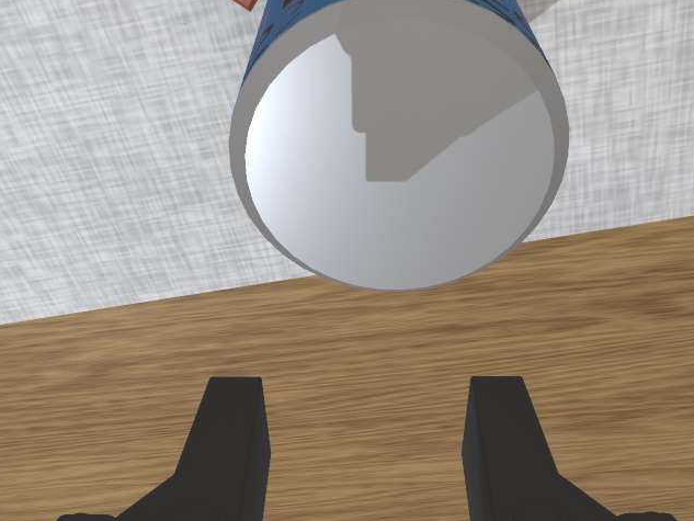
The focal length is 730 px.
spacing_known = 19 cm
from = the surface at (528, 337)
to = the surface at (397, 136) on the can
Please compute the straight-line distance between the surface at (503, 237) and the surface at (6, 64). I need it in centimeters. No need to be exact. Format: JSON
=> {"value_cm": 17}
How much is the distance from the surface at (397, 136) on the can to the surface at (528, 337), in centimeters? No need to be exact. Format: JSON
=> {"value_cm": 19}
